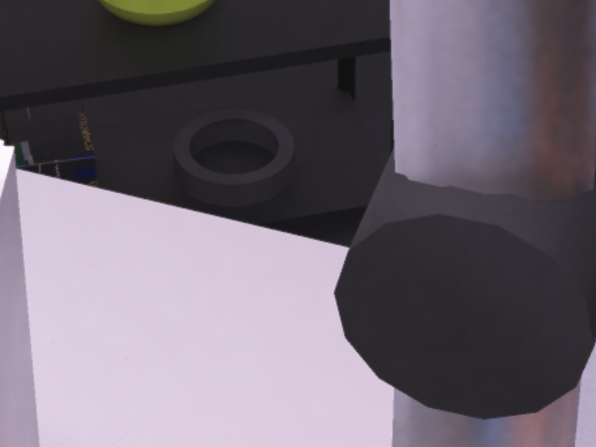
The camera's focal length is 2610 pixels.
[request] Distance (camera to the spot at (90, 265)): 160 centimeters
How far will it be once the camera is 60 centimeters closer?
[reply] 100 centimeters.
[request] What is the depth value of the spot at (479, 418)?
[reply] 122.5 centimeters.
